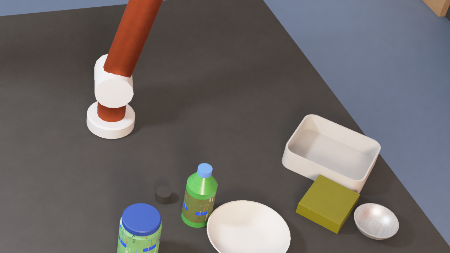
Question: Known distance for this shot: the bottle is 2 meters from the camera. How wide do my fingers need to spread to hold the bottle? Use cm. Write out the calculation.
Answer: Depth ≈ 200.0 cm, as given
Edges: (185, 192), (214, 198)
Span in the image = √((214 − 185)² + (198 − 192)²) = 30 px
Focal length ≈ 780 px
Physical span = depth × span in the image / focal length = 200.0 × 30 / 780 = 7.7 cm
